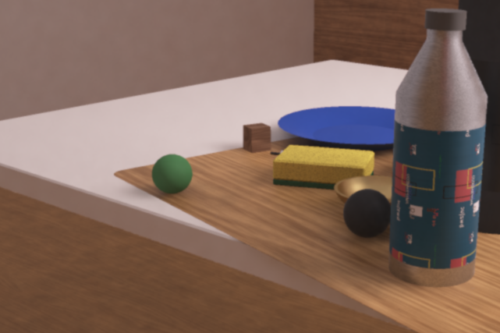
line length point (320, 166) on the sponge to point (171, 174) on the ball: 5.9 inches
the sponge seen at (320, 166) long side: 4.2 inches
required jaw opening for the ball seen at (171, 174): 1.5 inches
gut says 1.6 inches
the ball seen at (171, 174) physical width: 1.5 inches
